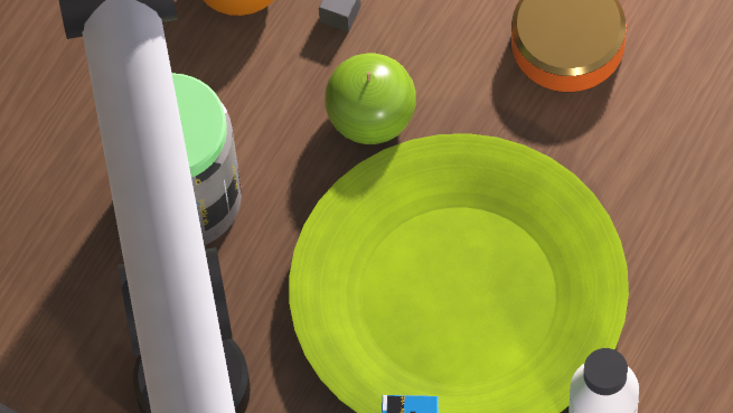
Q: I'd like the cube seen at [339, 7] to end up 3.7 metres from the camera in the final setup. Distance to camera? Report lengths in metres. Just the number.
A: 2.8
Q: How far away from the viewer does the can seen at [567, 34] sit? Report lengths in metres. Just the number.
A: 2.7
